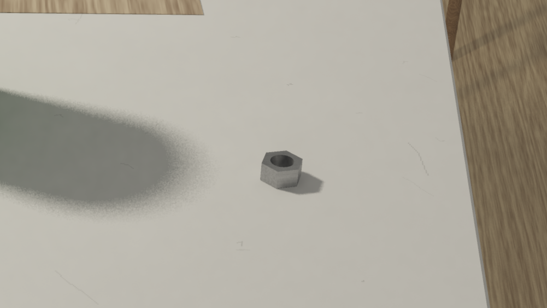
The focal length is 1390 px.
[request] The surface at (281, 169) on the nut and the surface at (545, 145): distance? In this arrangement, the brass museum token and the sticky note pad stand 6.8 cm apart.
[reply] 208.5 cm.
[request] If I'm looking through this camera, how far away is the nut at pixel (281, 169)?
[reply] 69.8 cm.
